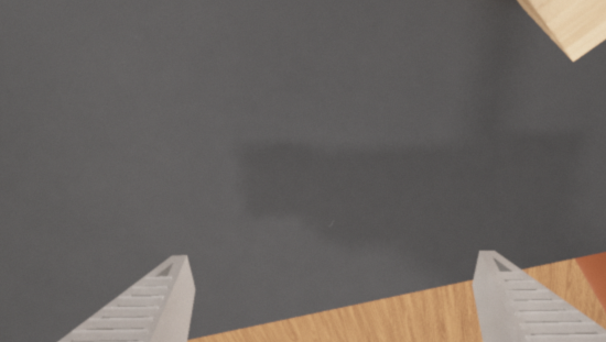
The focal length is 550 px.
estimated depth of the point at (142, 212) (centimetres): 23.7
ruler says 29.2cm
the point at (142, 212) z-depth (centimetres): 29.2
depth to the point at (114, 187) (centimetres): 28
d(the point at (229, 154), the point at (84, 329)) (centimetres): 13.6
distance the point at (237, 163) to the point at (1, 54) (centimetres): 11.1
